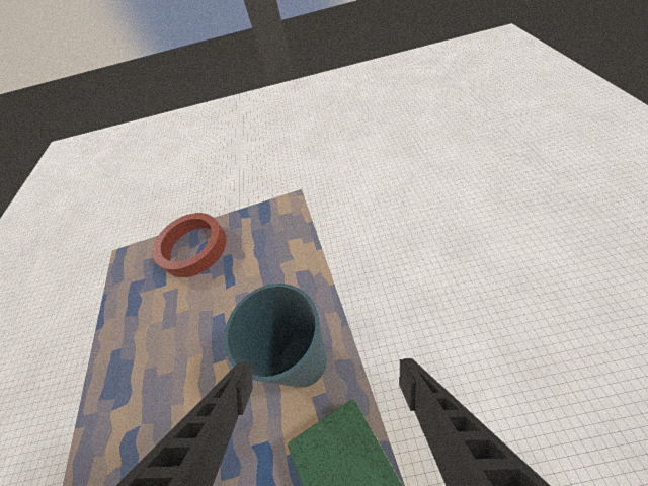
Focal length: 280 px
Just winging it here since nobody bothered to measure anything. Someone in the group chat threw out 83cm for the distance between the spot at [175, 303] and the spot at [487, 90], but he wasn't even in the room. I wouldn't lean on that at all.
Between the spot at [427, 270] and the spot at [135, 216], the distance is 48.2cm.
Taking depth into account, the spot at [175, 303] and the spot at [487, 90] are 64.3cm apart.
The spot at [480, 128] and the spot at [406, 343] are 38.9cm apart.
